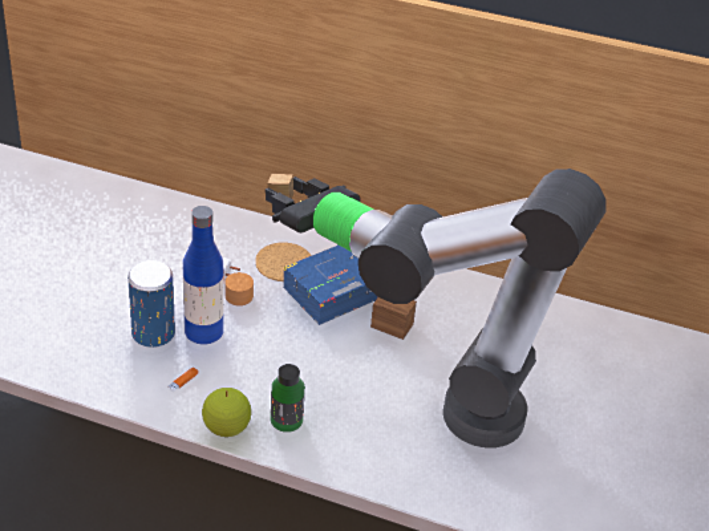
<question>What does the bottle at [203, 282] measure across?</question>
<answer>The width across the bottle at [203, 282] works out to 0.06 m.</answer>
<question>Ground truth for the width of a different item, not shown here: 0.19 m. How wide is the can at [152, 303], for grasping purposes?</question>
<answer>Measured across, the can at [152, 303] comes to 0.06 m.</answer>
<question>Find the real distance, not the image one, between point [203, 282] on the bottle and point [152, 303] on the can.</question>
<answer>A straight line from point [203, 282] on the bottle to point [152, 303] on the can would be 0.08 m long.</answer>
